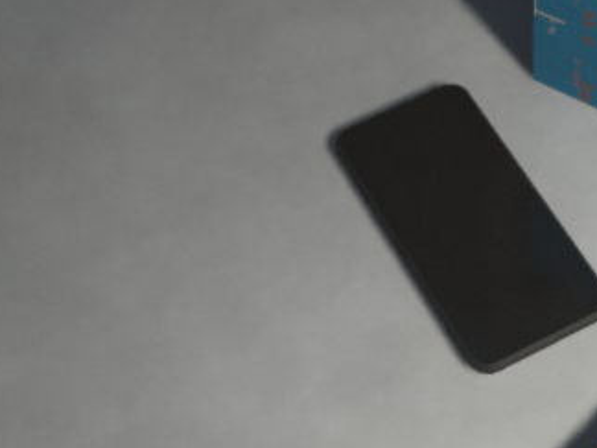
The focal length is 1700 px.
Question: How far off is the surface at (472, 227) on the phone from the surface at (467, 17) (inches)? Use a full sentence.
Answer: Measured in 3D, the distance from the surface at (472, 227) on the phone to the surface at (467, 17) is 5.4 inches.

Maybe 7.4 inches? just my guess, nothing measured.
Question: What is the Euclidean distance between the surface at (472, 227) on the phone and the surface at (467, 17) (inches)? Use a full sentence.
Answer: As the crow flies, the surface at (472, 227) on the phone to the surface at (467, 17) is 5.4 inches.

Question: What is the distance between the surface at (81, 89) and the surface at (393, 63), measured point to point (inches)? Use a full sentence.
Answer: The distance from the surface at (81, 89) to the surface at (393, 63) is 6.4 inches.

